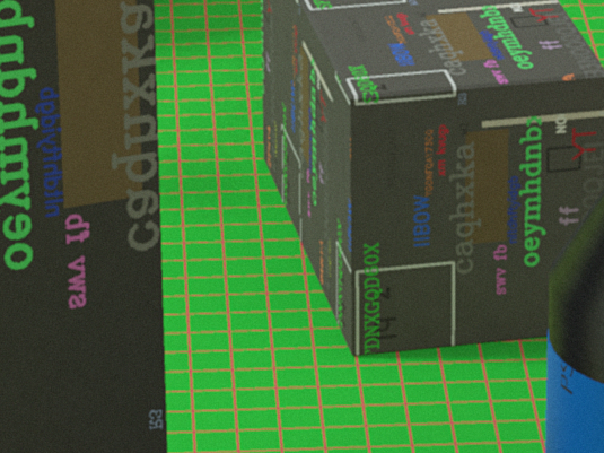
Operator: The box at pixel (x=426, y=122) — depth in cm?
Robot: 93.6 cm.
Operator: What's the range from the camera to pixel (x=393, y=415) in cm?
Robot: 93.3 cm.
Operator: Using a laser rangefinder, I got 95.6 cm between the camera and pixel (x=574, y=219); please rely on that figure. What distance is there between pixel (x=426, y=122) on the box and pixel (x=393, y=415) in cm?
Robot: 7.3 cm.
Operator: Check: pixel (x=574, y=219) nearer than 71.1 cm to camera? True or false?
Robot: False.
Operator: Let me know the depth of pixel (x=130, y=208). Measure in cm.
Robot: 78.8 cm.
